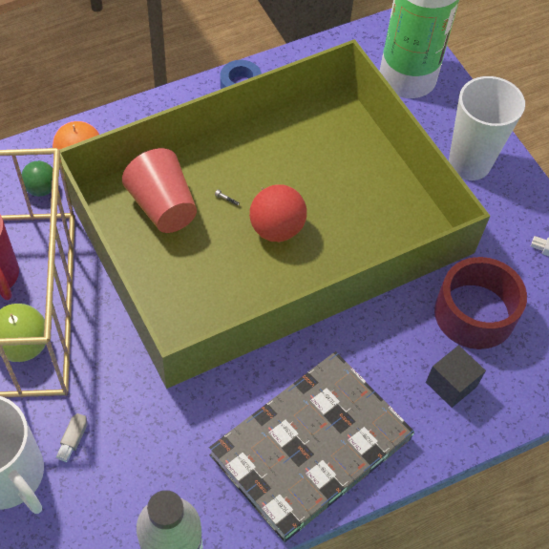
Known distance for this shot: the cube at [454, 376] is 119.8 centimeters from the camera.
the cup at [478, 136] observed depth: 133.1 centimeters
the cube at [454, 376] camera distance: 119.8 centimeters
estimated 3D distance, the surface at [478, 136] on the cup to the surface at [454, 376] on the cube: 34.8 centimeters
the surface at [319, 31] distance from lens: 268 centimeters
